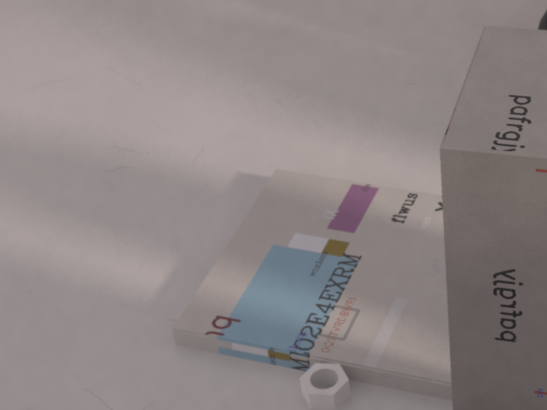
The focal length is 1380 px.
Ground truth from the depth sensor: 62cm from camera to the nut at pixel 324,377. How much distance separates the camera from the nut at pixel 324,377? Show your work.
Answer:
Distance from the camera = 62.0 cm (given)
Answer: 62.0 cm
